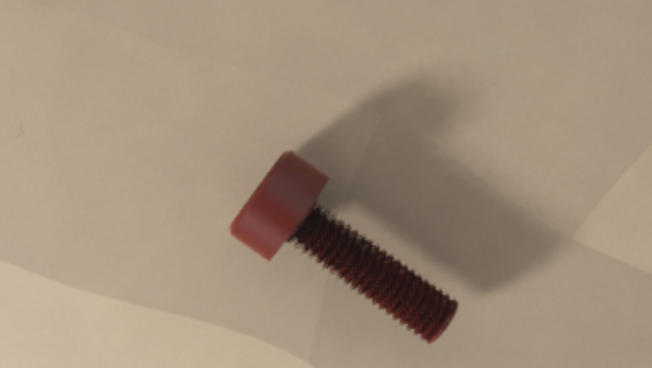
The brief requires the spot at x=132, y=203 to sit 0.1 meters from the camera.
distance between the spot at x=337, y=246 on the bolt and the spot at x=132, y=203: 0.05 meters
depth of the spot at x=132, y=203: 0.23 meters
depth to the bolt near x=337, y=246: 0.22 meters
